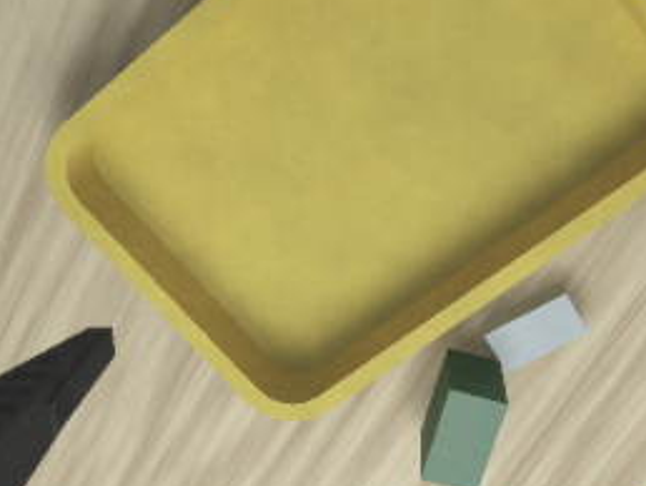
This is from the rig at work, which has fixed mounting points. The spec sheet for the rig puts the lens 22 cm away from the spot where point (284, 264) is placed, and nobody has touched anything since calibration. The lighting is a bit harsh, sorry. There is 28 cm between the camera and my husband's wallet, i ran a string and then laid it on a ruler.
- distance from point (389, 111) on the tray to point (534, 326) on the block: 8 cm
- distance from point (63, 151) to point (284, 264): 7.2 cm
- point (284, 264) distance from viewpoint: 22 cm
